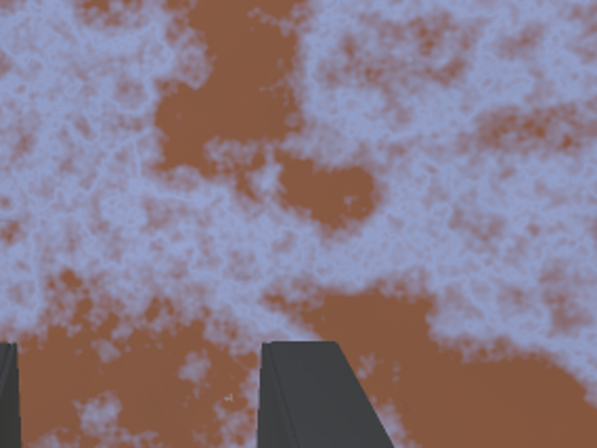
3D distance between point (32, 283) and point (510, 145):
156 millimeters.
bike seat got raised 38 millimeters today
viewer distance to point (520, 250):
262 millimeters.
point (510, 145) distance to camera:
259 millimeters.
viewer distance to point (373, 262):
264 millimeters.
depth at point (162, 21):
258 millimeters.
